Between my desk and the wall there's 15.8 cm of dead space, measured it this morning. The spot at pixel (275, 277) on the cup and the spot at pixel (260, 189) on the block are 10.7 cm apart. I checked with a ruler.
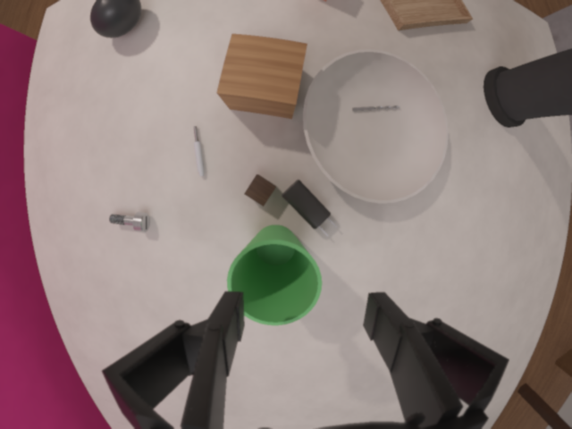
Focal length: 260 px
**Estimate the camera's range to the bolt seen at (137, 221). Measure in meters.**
approx. 0.305 meters

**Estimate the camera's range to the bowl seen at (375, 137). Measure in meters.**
approx. 0.319 meters

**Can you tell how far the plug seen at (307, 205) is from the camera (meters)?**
approx. 0.307 meters

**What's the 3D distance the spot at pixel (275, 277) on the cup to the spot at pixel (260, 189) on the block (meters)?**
0.107 meters

